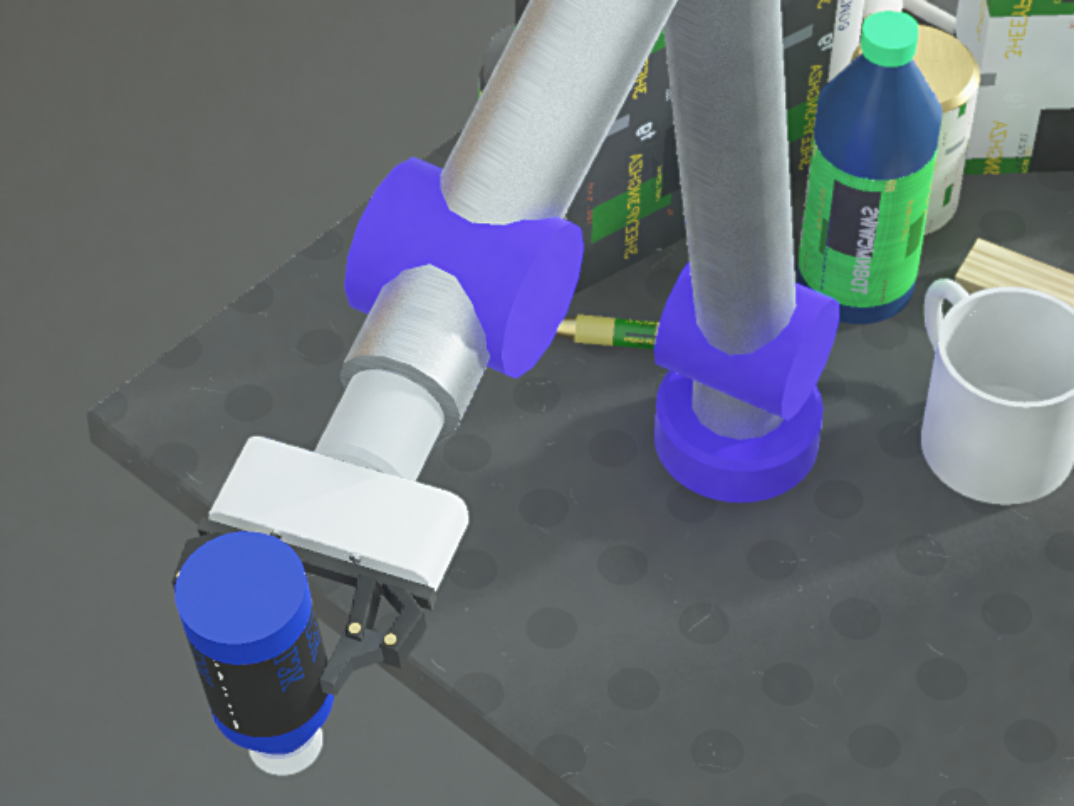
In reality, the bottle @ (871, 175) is 0.07 metres wide.
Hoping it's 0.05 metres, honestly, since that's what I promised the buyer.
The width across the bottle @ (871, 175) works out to 0.07 metres.
